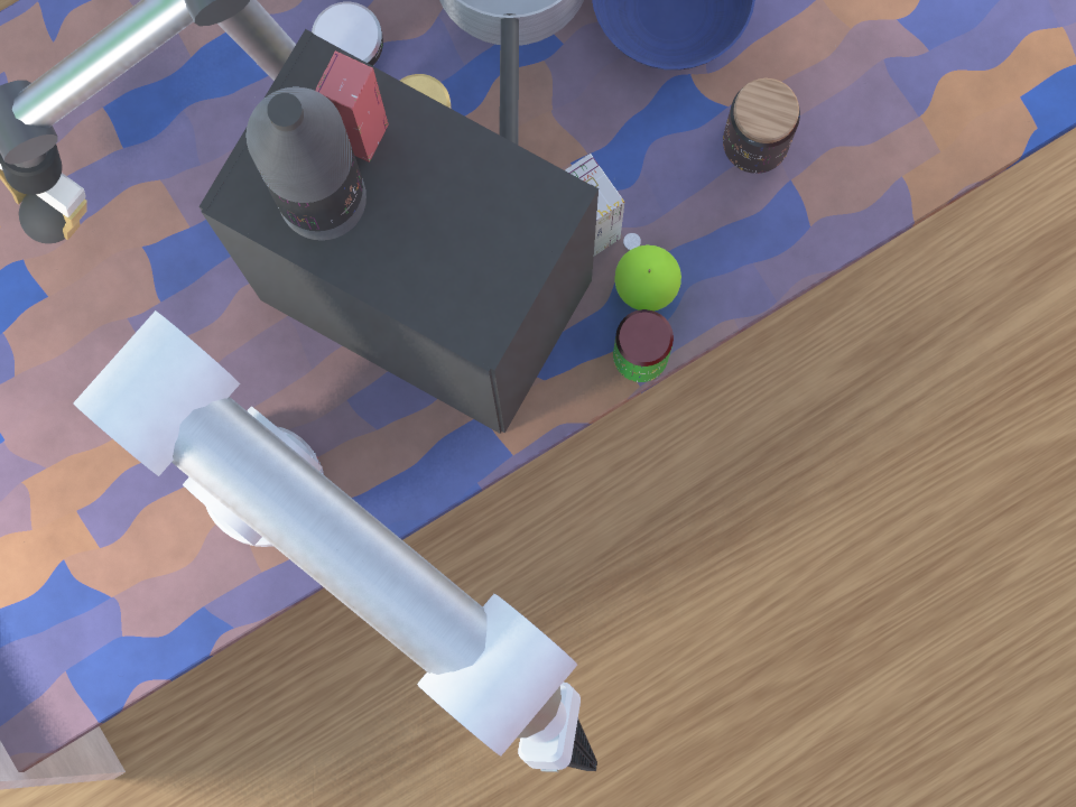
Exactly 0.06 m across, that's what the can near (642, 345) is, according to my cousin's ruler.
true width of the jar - 0.07 m.
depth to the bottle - 1.84 m.
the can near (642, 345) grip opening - 0.06 m.
